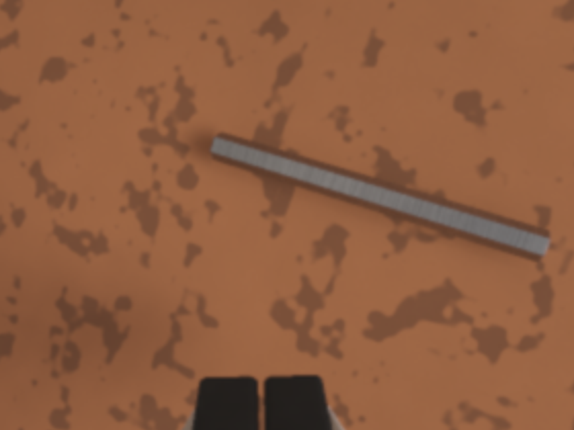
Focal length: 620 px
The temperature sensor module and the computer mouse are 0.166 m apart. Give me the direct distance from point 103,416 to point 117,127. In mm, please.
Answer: I'd say 59mm.
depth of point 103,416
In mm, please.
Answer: The camera is 124mm from point 103,416.
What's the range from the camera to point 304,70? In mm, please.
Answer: 114mm.
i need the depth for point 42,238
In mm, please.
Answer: It's about 128mm away.
